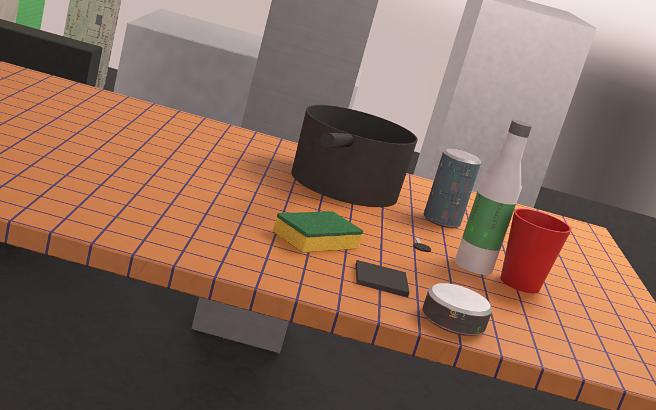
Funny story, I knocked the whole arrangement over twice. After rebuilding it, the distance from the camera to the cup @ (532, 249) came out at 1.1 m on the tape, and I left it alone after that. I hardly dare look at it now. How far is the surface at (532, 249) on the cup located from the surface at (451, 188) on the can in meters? 0.19 m
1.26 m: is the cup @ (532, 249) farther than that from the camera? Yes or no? no
